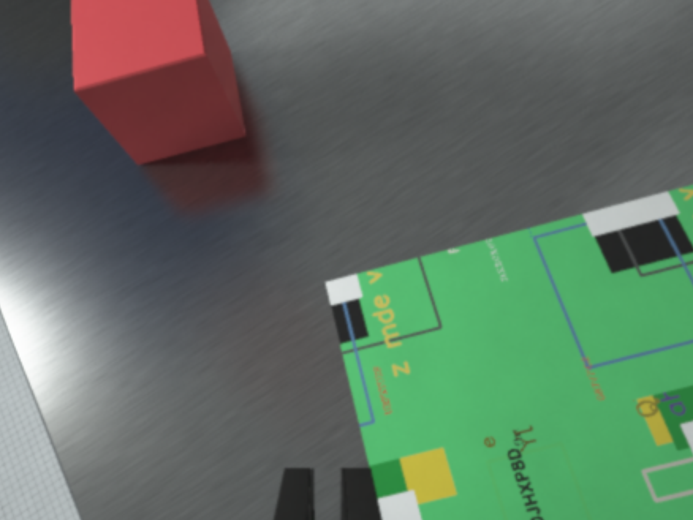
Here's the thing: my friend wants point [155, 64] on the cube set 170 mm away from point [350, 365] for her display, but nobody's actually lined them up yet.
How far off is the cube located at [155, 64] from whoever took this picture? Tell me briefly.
Looks like 208 mm.
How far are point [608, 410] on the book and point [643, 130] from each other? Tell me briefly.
Close to 123 mm.
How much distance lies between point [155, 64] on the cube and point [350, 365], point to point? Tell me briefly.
Looks like 136 mm.
